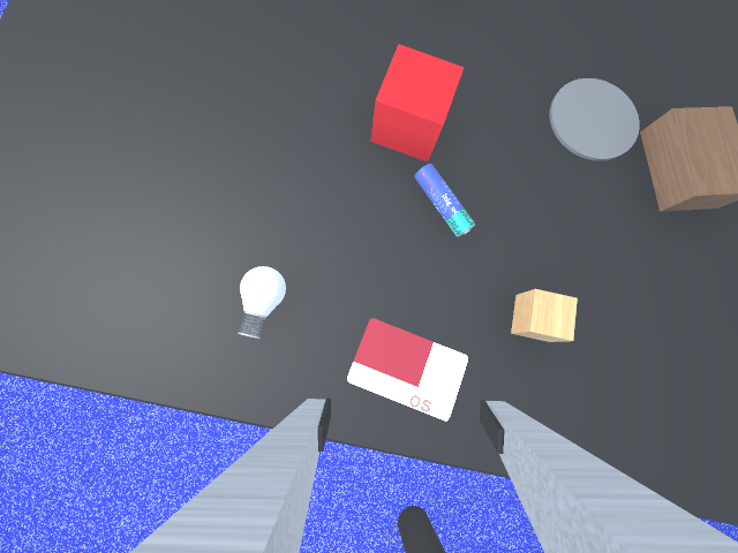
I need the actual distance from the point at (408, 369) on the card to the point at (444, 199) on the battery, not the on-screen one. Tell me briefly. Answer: Straight line: 142 millimeters.
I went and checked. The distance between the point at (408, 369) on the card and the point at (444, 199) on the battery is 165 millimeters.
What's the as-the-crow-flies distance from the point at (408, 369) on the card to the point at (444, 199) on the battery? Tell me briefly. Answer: From what you told me, 165 millimeters.
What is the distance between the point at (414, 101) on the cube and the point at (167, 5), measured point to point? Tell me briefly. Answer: Straight line: 309 millimeters.
